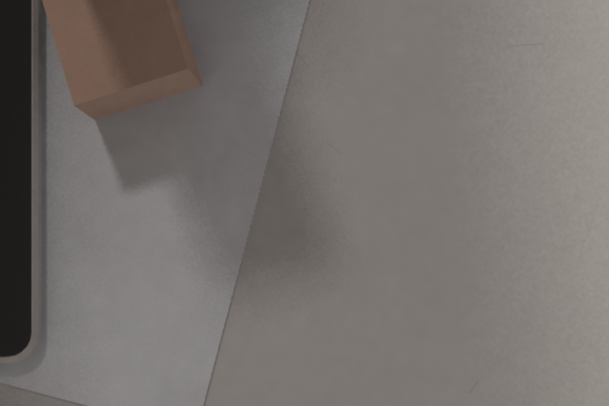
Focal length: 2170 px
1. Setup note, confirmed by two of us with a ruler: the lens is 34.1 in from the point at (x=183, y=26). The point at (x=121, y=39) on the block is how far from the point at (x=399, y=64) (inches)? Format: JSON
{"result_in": 4.5}
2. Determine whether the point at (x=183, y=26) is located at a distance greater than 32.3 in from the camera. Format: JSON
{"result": true}
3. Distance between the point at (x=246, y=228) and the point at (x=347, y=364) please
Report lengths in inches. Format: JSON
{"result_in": 2.6}
